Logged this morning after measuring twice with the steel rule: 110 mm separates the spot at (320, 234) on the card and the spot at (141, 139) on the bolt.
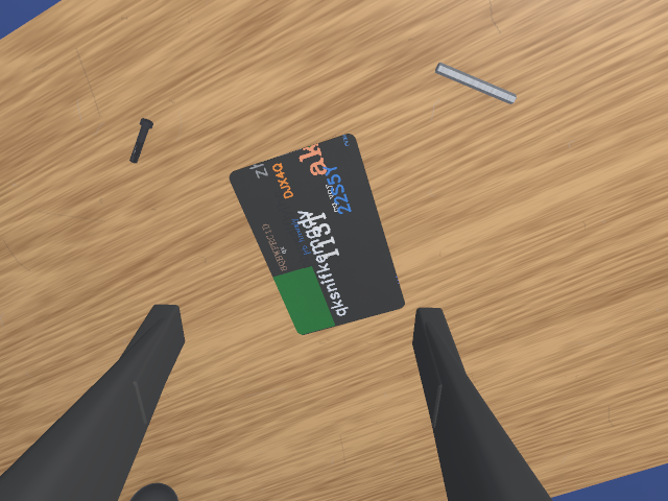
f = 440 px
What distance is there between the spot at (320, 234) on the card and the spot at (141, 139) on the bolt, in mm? 110 mm
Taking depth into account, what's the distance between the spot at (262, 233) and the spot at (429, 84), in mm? 124 mm
